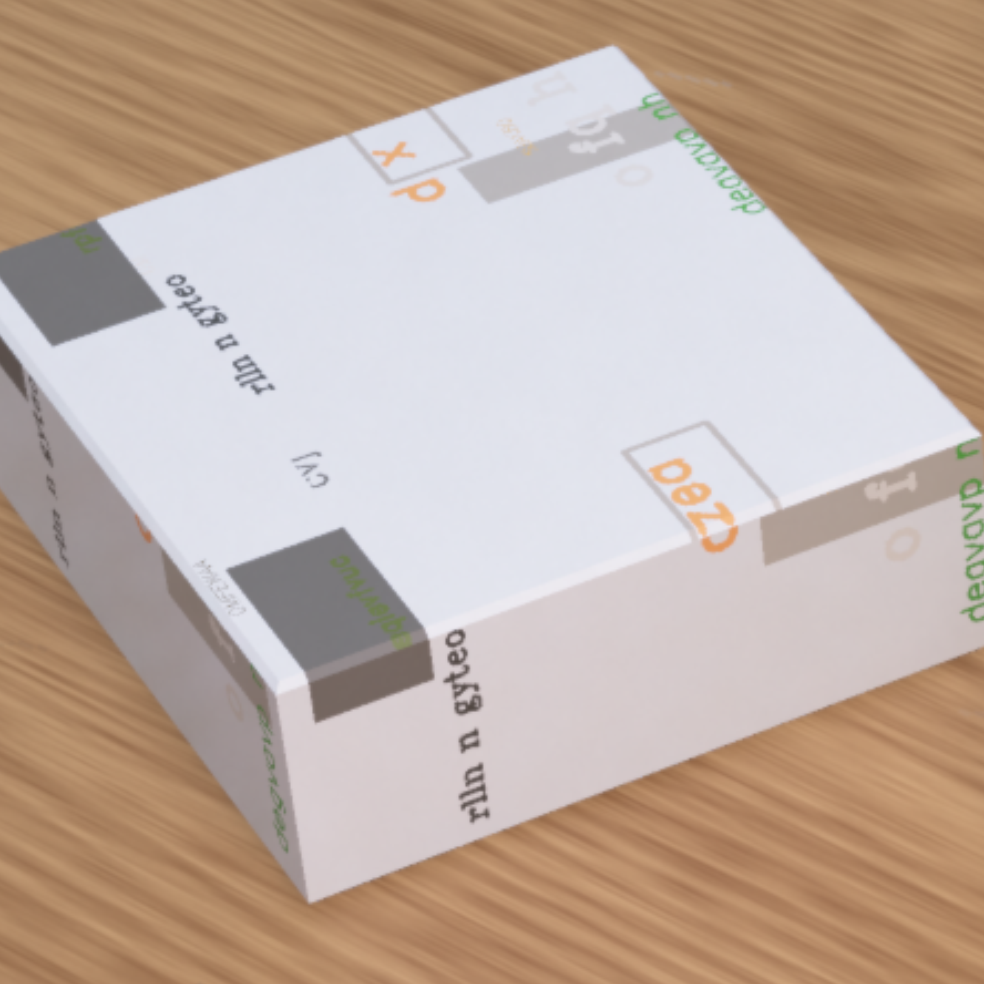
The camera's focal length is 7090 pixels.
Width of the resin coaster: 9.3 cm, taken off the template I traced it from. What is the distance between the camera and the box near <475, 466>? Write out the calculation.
Actual span ≈ 8.3 cm
Edges: (87, 602), (860, 308)
Span in the image = √((860 - 87)² + (602 - 308)²) = 827 px
Depth = focal length · actual span / span in the image = 7090 · 8.3 / 827 = 71.2 cm
